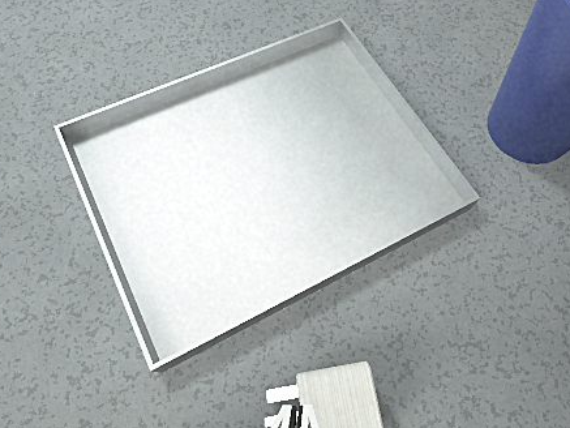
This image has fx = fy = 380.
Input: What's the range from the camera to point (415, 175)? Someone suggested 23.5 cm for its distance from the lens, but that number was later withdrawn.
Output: 24.4 cm
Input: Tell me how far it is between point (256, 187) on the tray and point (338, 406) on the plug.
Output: 14.3 cm
